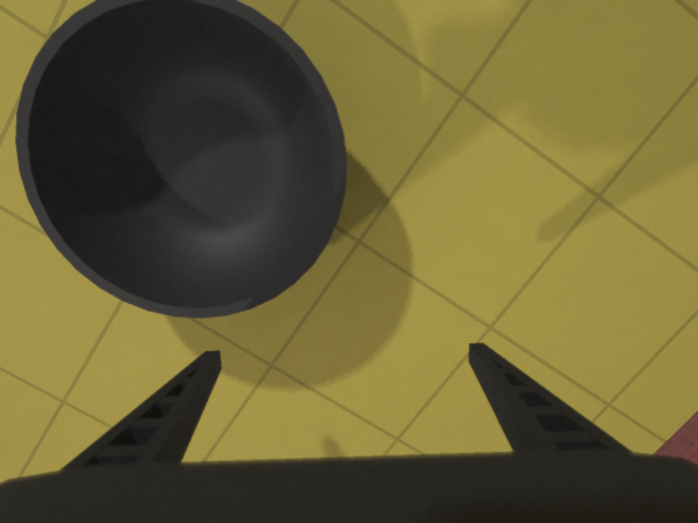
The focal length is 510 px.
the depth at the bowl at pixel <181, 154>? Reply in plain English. 15.1 centimetres, roughly.
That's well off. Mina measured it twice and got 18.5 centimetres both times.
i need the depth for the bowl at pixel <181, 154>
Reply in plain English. It's 18.5 centimetres away.
